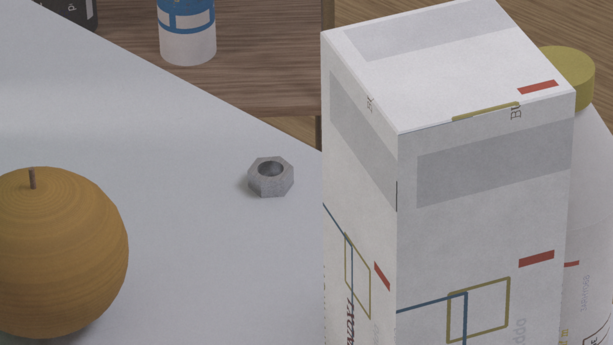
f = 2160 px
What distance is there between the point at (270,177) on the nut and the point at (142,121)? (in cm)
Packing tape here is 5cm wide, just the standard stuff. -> 9cm.
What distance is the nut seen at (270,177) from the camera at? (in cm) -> 102.7cm.
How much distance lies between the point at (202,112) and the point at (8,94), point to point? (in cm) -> 10.1cm.
